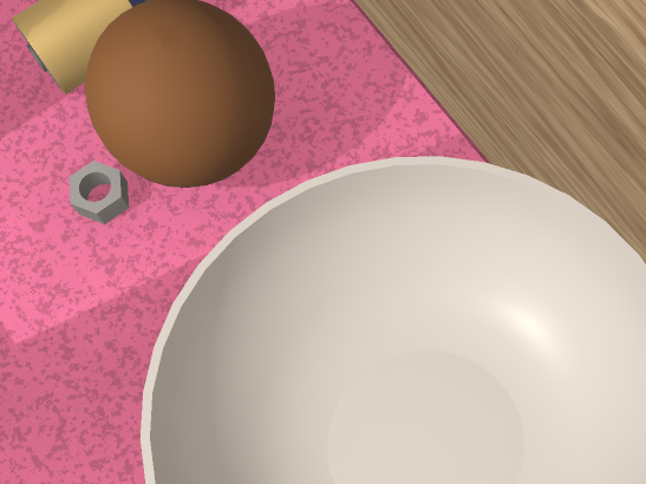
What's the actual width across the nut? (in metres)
0.021
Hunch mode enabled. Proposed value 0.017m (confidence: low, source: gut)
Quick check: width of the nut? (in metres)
0.021
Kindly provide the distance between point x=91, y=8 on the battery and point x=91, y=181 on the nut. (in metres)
0.063
